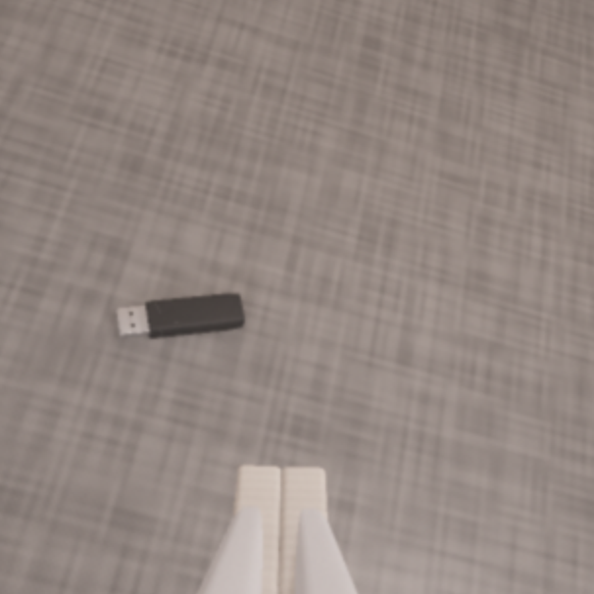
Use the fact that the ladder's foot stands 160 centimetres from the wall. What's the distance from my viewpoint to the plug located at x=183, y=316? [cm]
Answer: 31.4 centimetres
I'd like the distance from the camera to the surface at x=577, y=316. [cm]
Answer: 37.3 centimetres
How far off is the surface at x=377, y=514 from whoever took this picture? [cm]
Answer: 30.5 centimetres
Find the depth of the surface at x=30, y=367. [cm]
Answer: 30 centimetres
